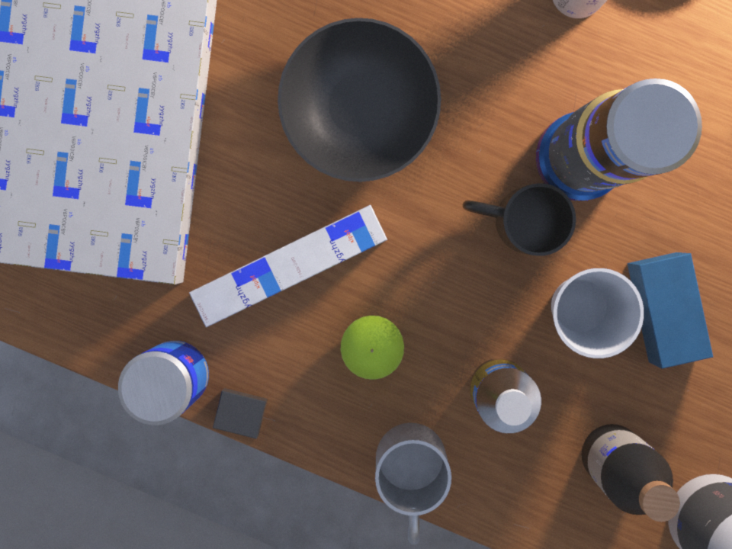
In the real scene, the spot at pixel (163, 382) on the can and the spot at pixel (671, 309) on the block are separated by 472 millimetres, point to point.
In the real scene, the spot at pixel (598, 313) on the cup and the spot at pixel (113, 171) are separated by 484 millimetres, point to point.
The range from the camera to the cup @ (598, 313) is 1283 millimetres.
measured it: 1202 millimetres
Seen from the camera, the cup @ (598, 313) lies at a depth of 1202 millimetres.
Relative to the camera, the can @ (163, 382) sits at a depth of 1098 millimetres.
